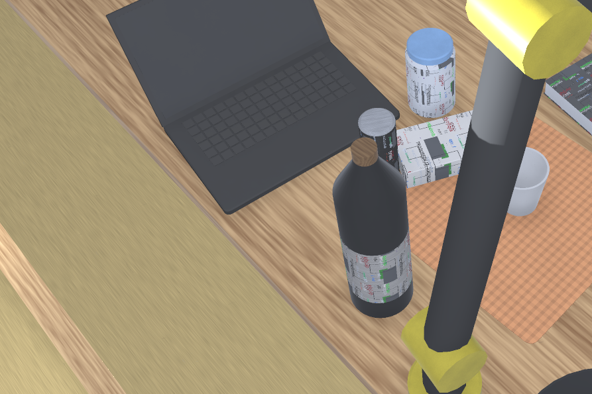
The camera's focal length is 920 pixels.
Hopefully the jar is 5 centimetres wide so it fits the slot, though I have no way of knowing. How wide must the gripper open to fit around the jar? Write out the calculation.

Depth ≈ 140.8 cm
Endpoints: (406, 72), (455, 72)
Size in pixels = 455 - 406 = 49 px
Real size = depth · size in pixels / focal length = 140.8 · 49 / 920 = 7.5 cm
